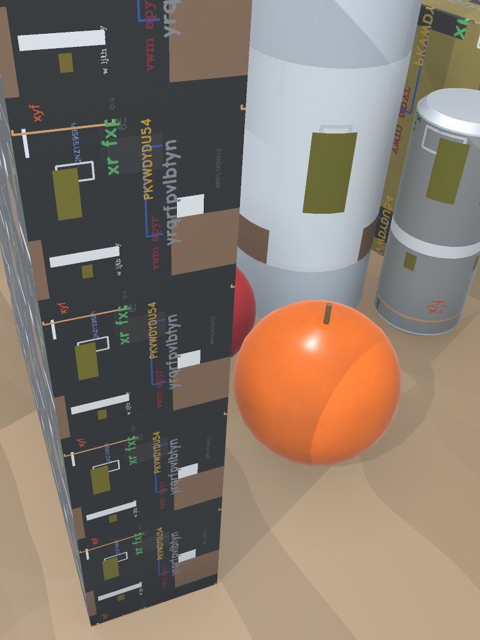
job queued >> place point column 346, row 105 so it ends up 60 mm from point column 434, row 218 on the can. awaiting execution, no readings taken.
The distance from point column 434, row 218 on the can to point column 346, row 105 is 78 mm.
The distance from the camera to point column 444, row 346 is 415 mm.
